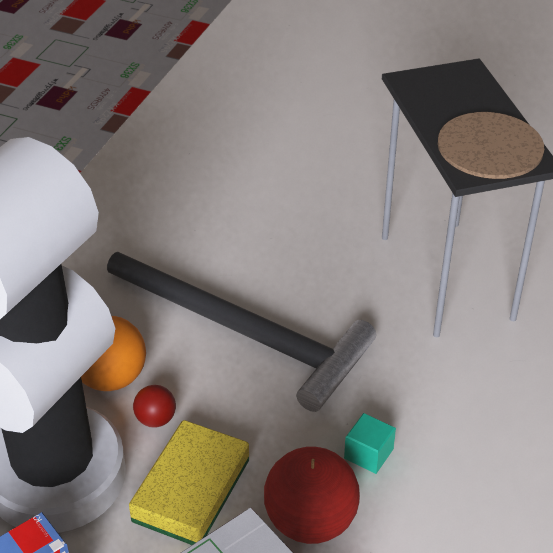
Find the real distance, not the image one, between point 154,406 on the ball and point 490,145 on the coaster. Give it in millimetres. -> 390 millimeters.
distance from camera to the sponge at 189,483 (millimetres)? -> 1003 millimeters.
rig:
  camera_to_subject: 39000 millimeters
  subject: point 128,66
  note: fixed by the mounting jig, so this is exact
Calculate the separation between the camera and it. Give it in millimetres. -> That 39000 millimeters doesn't fit this picture. I'd estimate 3015 millimeters.
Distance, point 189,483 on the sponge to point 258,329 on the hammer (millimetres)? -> 198 millimeters.
